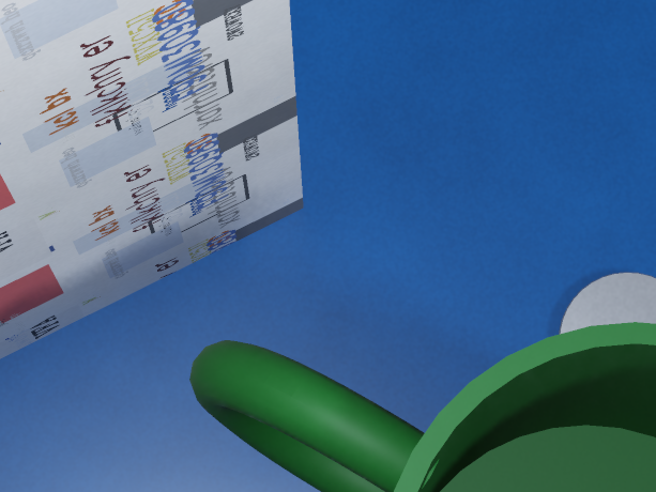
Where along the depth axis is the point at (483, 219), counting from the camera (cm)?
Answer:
48
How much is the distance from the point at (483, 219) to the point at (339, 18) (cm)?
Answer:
4.3
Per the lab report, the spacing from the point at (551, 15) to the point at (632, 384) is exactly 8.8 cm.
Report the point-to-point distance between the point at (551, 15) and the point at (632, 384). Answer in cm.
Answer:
8.8
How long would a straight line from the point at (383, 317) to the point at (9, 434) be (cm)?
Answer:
6.6
